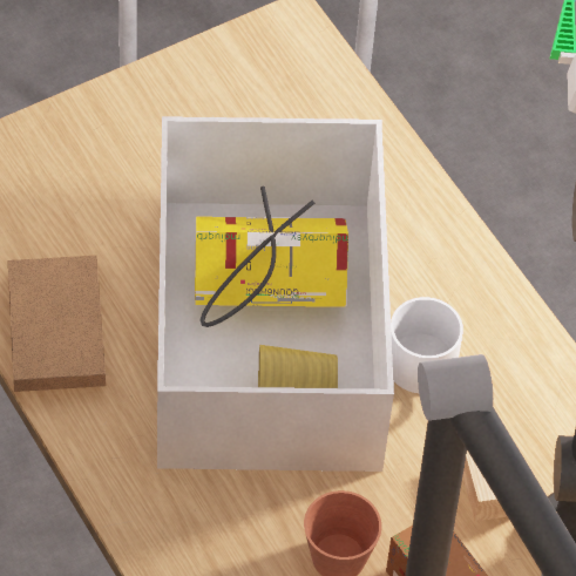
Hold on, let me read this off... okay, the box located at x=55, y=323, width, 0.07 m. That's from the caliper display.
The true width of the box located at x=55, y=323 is 0.07 m.
